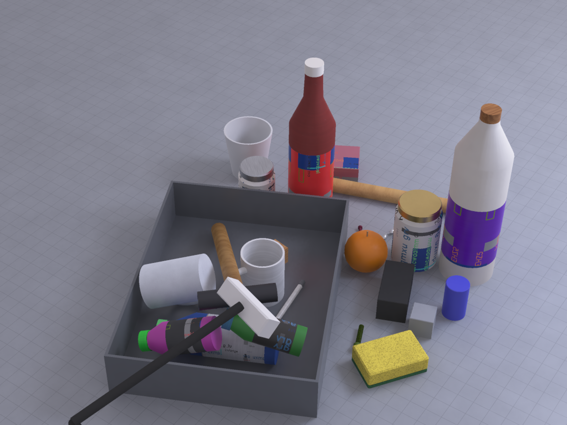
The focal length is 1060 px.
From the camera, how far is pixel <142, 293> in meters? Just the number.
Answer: 1.57
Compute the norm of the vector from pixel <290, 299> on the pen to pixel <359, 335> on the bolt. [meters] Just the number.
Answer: 0.13
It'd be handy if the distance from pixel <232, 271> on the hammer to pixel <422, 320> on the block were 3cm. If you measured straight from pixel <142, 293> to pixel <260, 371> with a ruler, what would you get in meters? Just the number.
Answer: 0.21
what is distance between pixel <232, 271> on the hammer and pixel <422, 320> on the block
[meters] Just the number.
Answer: 0.3
